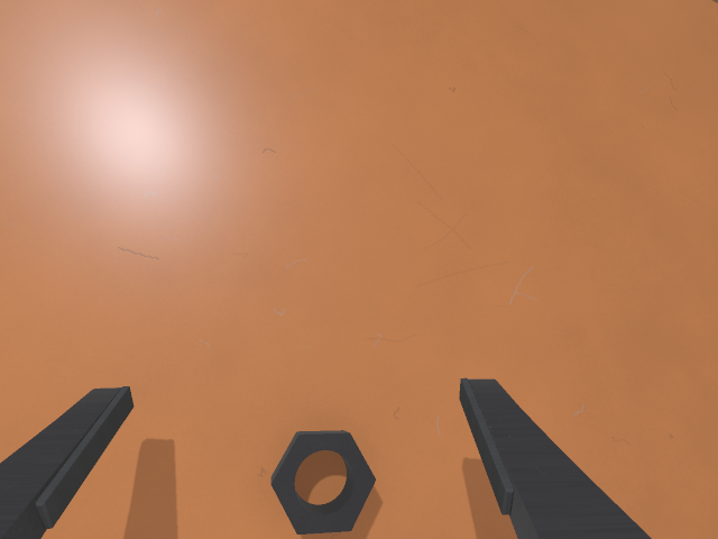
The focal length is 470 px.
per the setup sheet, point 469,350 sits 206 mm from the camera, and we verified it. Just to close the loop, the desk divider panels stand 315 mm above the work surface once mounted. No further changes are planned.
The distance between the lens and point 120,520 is 166 mm.
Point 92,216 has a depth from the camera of 192 mm.
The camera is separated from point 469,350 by 206 mm.
